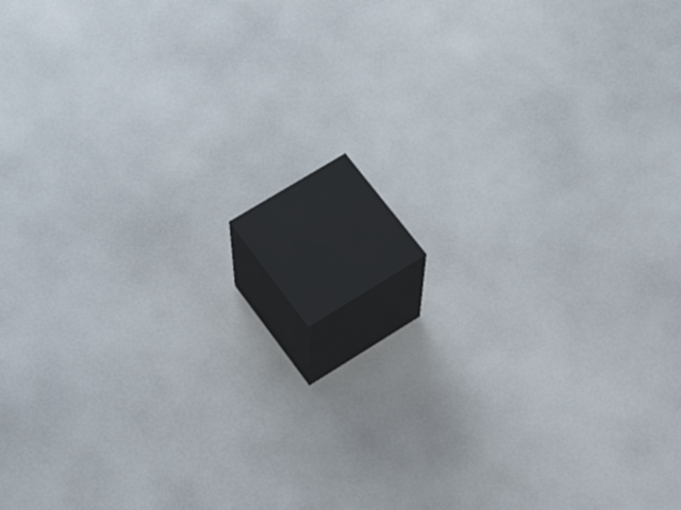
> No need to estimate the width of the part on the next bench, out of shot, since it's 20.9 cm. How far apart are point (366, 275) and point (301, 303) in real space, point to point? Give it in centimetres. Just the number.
2.3
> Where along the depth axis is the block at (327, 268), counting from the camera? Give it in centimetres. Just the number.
61
